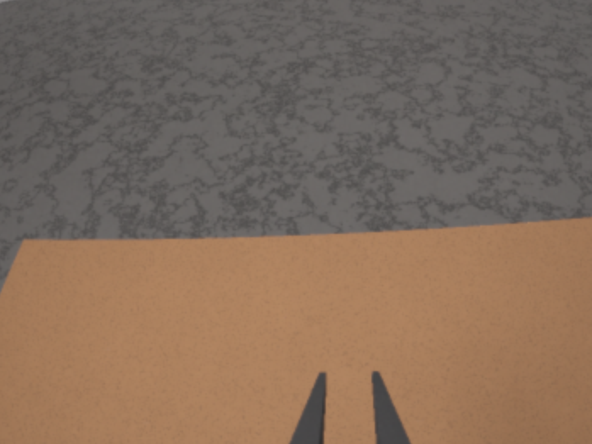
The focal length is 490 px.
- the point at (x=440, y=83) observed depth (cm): 241.6
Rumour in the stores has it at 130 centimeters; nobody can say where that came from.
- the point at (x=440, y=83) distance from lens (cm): 241.6
